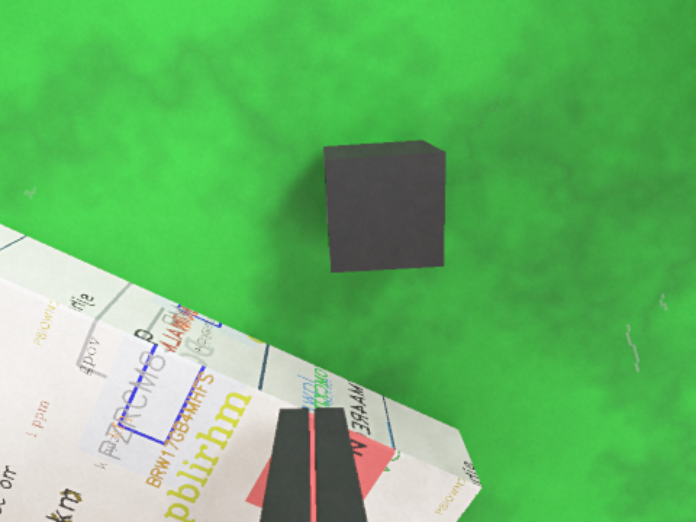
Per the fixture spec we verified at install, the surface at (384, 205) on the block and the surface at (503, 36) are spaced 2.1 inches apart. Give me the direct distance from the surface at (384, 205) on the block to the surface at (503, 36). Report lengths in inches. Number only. 2.1
